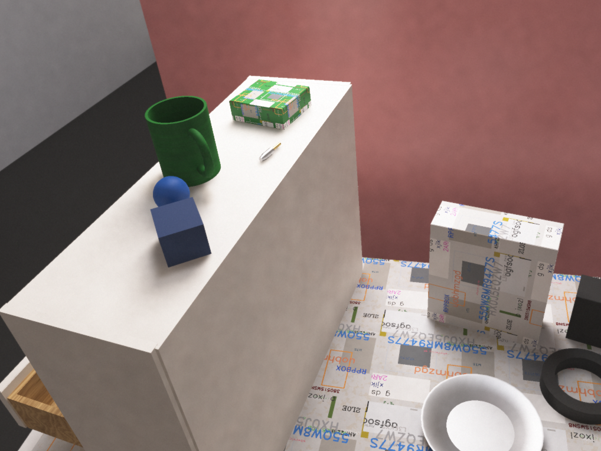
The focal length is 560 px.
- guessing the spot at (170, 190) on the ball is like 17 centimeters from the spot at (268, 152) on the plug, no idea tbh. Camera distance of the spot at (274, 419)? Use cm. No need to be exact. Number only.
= 72
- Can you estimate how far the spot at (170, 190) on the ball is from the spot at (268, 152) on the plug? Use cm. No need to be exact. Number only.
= 14
